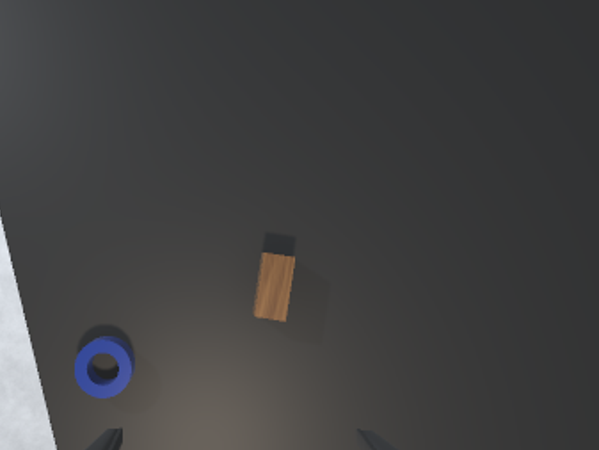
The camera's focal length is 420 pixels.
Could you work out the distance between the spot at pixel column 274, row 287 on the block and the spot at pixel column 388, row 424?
About 182 mm
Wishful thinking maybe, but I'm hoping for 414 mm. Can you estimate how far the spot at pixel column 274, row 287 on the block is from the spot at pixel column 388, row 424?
About 182 mm
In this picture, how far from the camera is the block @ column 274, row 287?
About 404 mm
